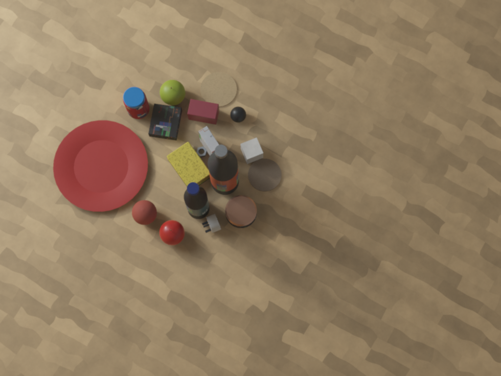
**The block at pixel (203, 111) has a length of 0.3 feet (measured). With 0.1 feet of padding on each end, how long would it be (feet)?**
It works out to 0.5 feet.

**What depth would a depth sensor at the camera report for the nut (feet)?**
Depth: 9.1 feet.

